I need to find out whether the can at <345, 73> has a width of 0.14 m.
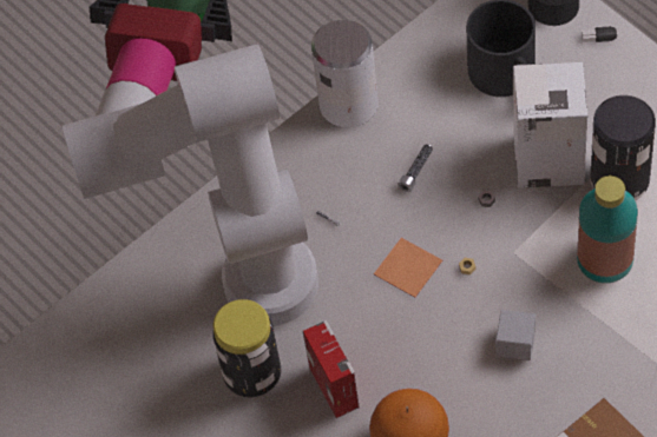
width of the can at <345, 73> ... 0.06 m
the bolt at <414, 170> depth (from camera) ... 2.32 m
